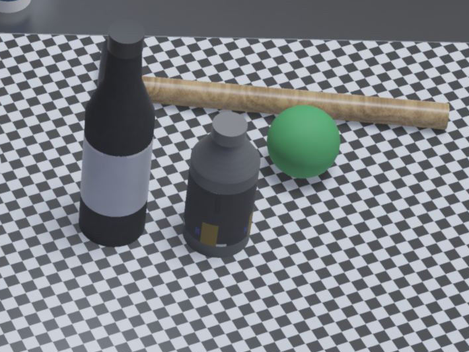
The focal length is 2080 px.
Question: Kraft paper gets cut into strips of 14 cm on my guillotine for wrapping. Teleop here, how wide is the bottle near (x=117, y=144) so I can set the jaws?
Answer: 6 cm

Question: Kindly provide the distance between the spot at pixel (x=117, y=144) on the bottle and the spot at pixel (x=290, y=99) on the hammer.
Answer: 26 cm

